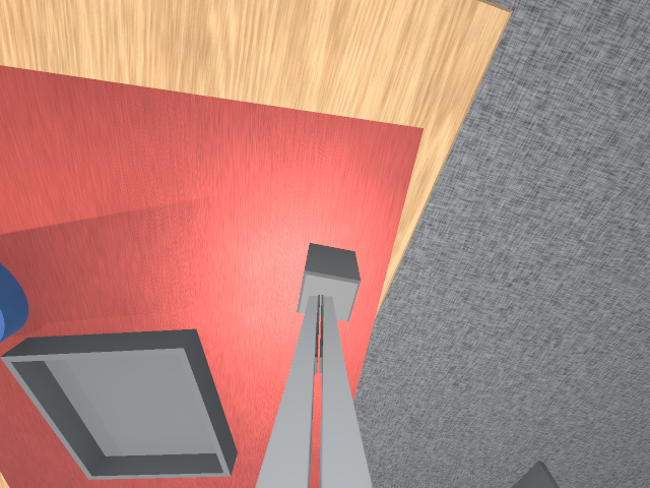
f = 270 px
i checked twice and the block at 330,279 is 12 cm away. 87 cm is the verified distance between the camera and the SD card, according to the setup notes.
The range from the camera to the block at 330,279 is 12 cm.
